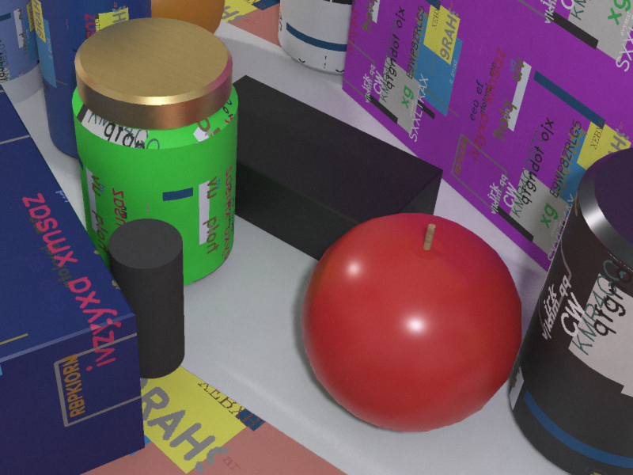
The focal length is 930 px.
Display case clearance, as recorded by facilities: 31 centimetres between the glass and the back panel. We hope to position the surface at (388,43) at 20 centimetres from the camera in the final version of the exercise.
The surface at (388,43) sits 47.5 centimetres from the camera.
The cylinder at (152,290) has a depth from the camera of 33.5 centimetres.
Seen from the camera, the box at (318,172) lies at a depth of 41.9 centimetres.
